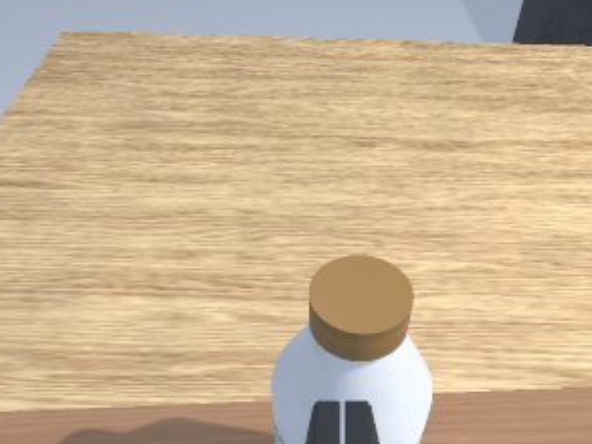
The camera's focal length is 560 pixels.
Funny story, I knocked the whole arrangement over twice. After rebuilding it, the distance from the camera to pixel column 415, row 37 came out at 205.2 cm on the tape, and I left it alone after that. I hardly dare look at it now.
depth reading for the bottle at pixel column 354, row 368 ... 13.4 cm
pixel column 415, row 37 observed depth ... 205.2 cm
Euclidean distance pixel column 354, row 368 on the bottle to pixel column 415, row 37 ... 207.4 cm
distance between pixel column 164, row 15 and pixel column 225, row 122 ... 191.4 cm
